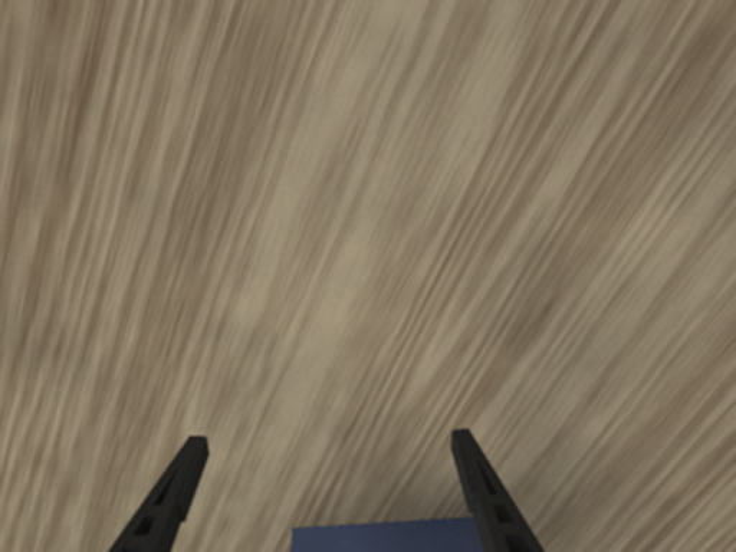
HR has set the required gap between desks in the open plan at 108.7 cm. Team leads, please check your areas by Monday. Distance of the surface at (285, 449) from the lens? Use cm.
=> 23.7 cm
